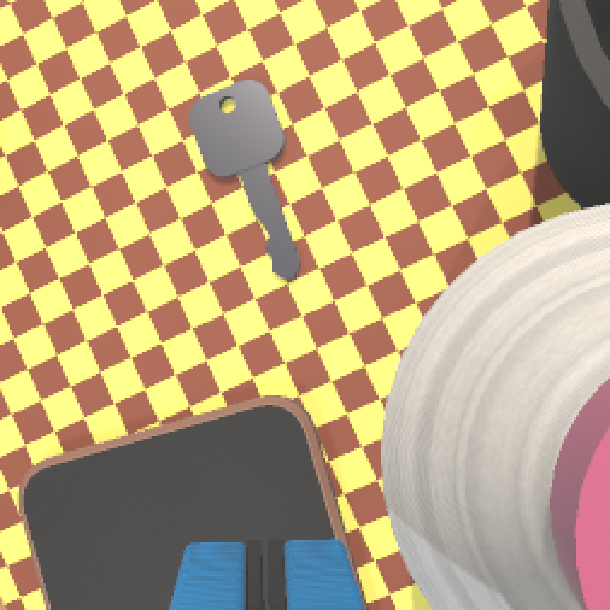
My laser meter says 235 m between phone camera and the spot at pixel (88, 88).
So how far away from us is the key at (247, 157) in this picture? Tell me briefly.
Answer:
Around 226mm.
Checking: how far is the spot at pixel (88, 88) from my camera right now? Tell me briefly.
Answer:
235 m can't be right. It looks like about 235mm.
